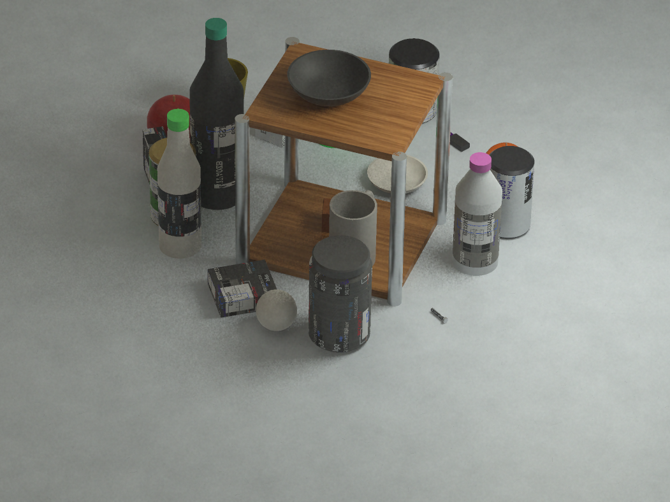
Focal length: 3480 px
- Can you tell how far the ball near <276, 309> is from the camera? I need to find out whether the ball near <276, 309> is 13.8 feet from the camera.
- I'd say 15.6 feet.
